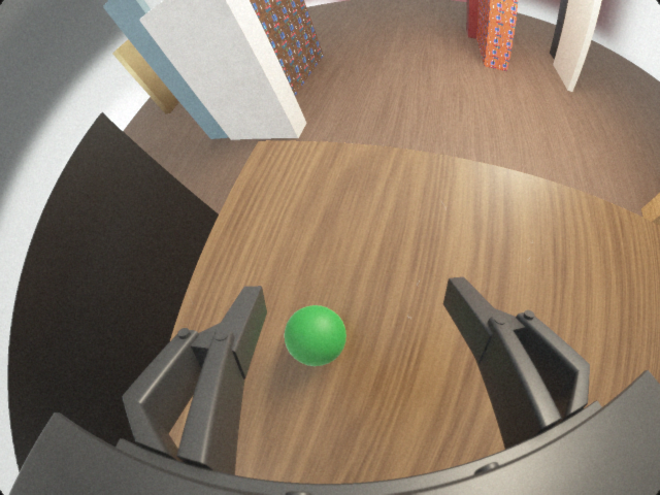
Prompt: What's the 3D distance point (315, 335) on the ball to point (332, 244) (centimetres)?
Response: Around 8.8 centimeters, point to point.

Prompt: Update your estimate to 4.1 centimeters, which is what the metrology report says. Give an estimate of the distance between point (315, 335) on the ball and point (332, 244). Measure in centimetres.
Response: It's 4.1 centimeters.

